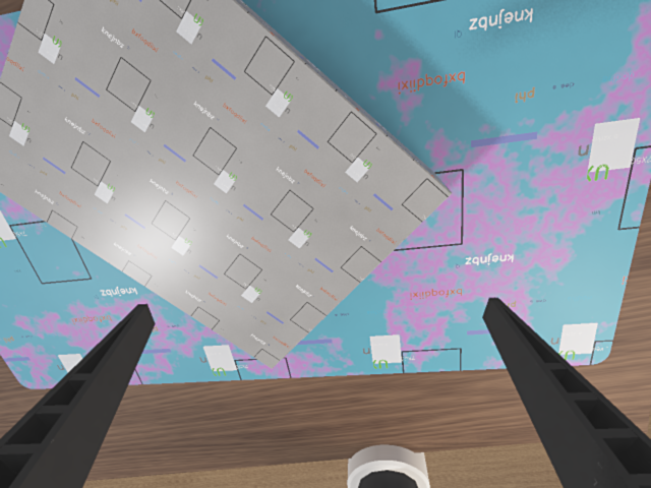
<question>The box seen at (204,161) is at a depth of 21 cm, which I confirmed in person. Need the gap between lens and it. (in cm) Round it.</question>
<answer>21 cm</answer>
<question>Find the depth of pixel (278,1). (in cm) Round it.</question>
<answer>22 cm</answer>
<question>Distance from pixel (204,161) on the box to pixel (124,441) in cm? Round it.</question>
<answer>40 cm</answer>
